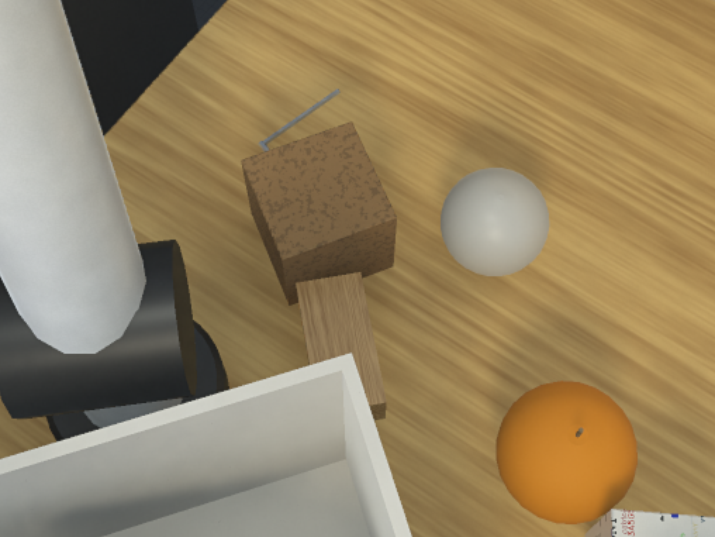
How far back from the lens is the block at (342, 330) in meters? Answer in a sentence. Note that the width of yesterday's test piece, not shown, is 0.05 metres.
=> The distance from the camera to the block at (342, 330) is 0.65 metres.
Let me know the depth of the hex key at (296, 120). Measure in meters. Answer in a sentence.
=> The camera is separated from the hex key at (296, 120) by 0.74 metres.
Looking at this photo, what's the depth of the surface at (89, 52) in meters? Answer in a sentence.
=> In camera coordinates, the surface at (89, 52) has a depth of 1.2 metres.
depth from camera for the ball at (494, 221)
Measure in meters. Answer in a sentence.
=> Measured from the camera, the ball at (494, 221) is 0.64 metres away.
